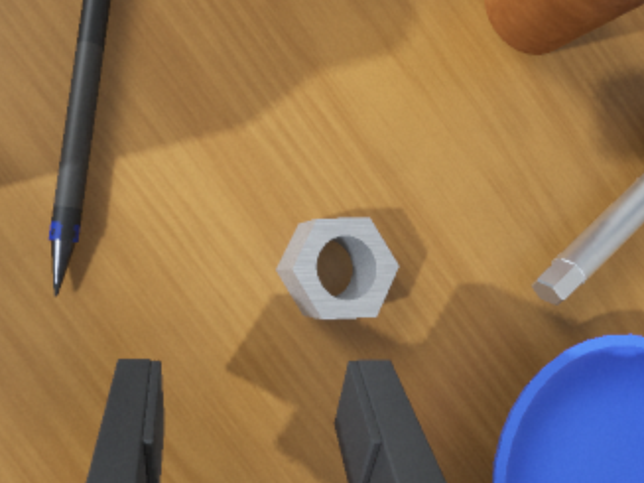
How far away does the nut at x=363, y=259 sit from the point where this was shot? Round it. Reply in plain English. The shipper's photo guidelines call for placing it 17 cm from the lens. Along the camera's viewing axis, the nut at x=363, y=259 is 15 cm out.
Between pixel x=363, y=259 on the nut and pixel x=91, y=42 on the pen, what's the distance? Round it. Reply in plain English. In the real scene, pixel x=363, y=259 on the nut and pixel x=91, y=42 on the pen are separated by 9 cm, point to point.
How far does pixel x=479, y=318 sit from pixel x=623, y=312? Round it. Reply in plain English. Going straight from pixel x=623, y=312 to pixel x=479, y=318 covers 5 cm.
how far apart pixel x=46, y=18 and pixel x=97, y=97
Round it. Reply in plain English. A straight line from pixel x=46, y=18 to pixel x=97, y=97 would be 3 cm long.
